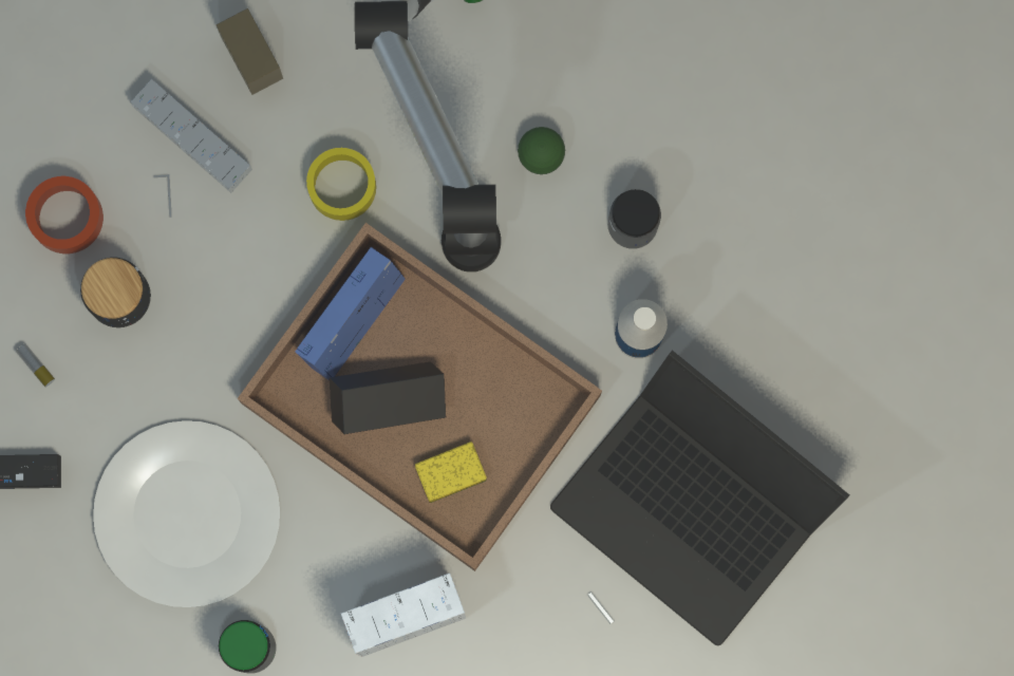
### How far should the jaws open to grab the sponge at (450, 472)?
0.06 metres

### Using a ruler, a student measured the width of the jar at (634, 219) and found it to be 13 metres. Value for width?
Roughly 0.07 metres. The 13 metres figure must have the wrong number or unit.

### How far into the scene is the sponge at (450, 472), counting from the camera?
4.45 metres

